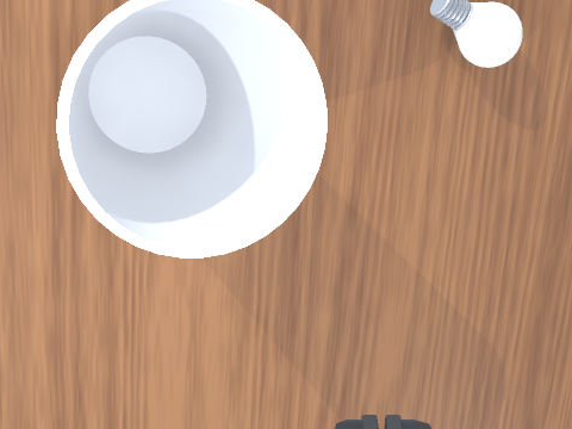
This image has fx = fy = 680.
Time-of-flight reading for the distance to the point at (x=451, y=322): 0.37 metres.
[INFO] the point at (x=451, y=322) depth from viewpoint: 0.37 metres
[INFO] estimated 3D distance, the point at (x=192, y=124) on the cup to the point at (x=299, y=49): 0.1 metres
